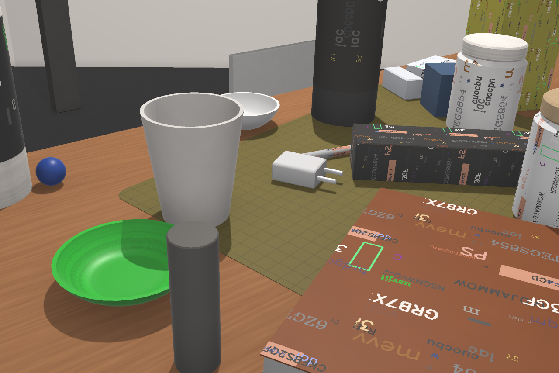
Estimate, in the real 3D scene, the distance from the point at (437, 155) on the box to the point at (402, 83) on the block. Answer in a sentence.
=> Measured in 3D, the distance from the point at (437, 155) on the box to the point at (402, 83) on the block is 9.7 inches.
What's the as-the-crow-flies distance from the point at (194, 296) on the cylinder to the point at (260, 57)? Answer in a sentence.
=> The direct distance between the point at (194, 296) on the cylinder and the point at (260, 57) works out to 97.7 inches.
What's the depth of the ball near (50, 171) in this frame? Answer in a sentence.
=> Seen from the camera, the ball near (50, 171) lies at a depth of 20.6 inches.
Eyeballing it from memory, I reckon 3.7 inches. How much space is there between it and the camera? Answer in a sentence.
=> The camera is separated from the ball near (50, 171) by 20.6 inches.
